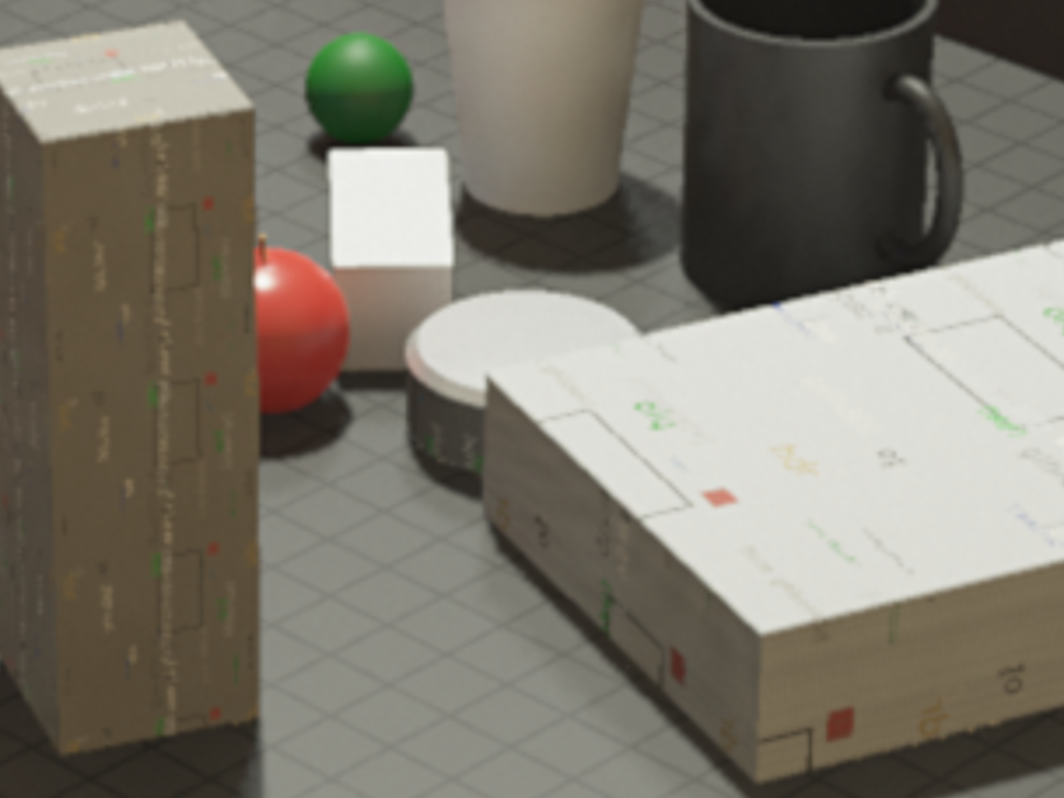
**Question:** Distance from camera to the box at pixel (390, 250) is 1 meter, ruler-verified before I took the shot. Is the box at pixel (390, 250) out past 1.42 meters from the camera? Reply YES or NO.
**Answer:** NO.

